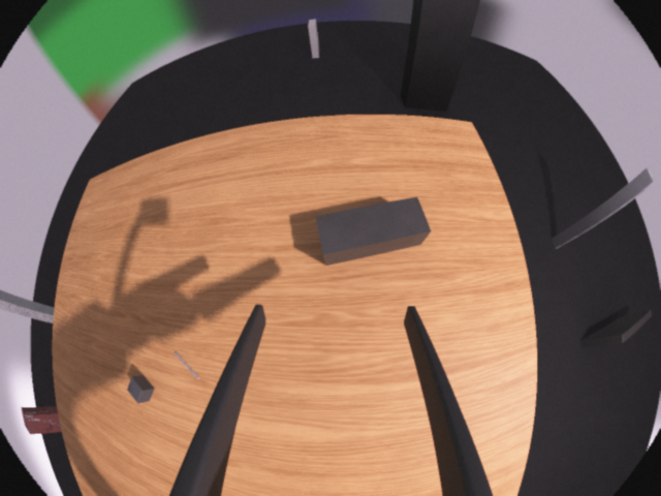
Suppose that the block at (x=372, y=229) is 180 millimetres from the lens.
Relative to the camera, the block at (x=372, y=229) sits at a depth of 180 millimetres.
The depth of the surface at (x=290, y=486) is 132 millimetres.
